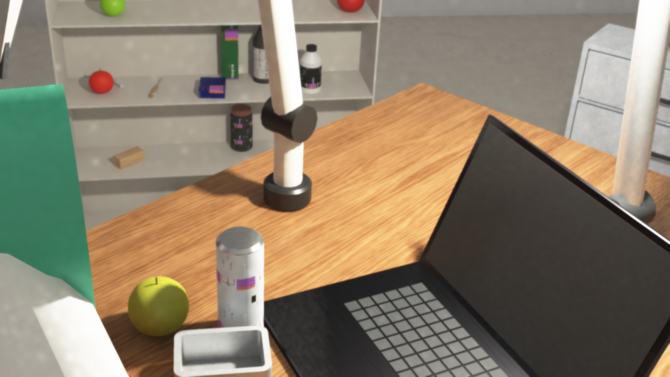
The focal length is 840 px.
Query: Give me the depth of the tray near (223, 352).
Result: 94.7 cm
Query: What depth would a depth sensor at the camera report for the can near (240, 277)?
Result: 92.3 cm
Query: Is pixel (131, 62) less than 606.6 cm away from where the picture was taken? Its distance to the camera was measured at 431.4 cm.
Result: Yes
